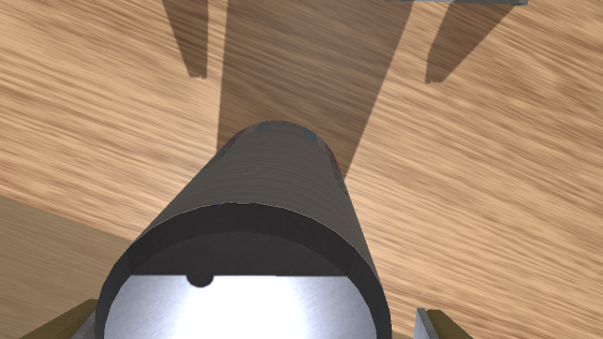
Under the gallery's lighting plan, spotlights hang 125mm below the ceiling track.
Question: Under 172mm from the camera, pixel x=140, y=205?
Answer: no

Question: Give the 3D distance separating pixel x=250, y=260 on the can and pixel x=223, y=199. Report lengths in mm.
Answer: Roughly 14mm.

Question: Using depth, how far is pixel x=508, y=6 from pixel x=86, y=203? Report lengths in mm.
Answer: I get 233mm.

